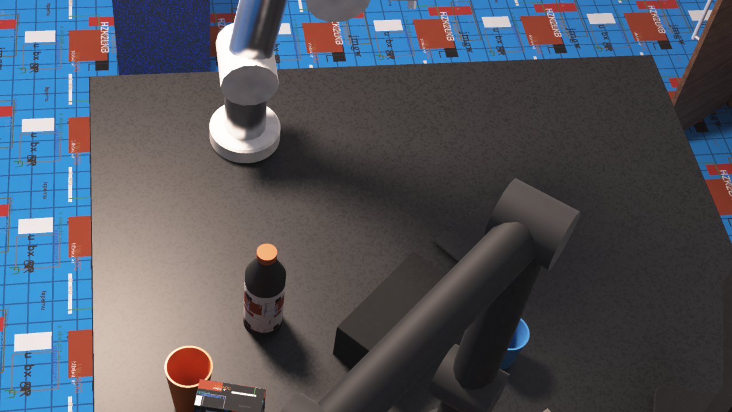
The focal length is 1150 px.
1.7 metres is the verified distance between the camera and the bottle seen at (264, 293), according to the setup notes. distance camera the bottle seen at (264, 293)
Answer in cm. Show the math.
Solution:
Distance from the camera ≈ 170.0 cm (as stated)
There's nothing to calculate: the depth is 170.0 cm.
